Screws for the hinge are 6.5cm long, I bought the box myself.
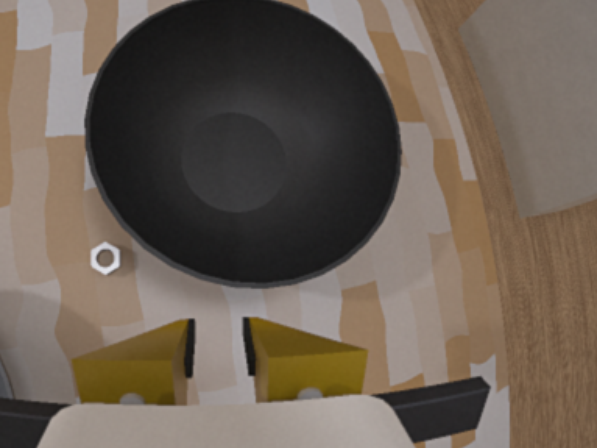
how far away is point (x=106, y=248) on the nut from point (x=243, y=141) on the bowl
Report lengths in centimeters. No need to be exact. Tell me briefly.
About 13cm, straight-line.
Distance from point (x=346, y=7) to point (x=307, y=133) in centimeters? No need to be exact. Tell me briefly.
Straight line: 16cm.
